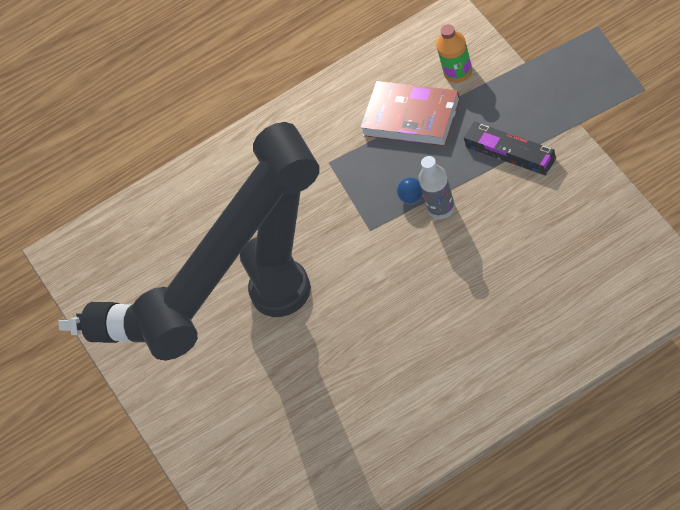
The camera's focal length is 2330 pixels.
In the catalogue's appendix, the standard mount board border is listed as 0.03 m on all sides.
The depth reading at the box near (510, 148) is 4.91 m.
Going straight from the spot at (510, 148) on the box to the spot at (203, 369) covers 0.8 m.
